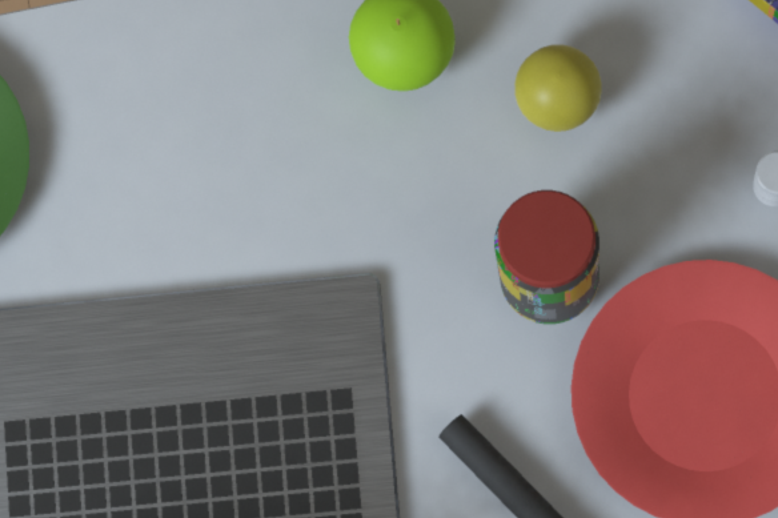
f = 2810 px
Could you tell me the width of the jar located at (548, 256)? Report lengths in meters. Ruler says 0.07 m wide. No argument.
0.07 m
